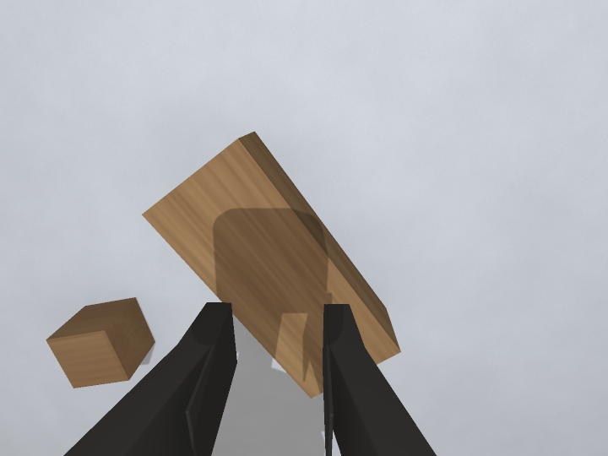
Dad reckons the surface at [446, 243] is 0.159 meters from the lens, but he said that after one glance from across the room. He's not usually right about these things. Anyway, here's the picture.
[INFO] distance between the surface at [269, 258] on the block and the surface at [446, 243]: 0.088 meters
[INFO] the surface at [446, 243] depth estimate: 0.163 meters
